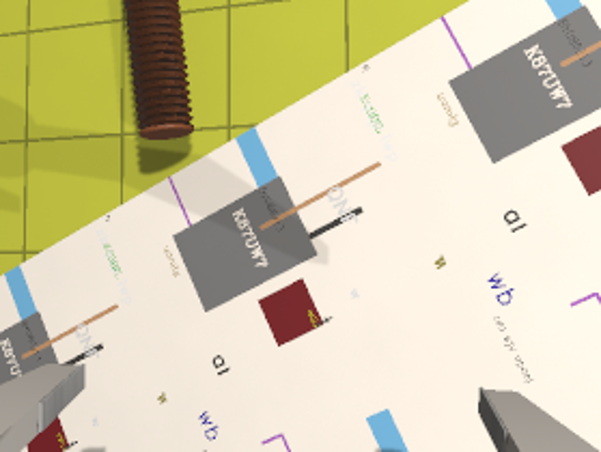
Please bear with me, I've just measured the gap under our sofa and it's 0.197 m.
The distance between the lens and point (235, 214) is 0.239 m.
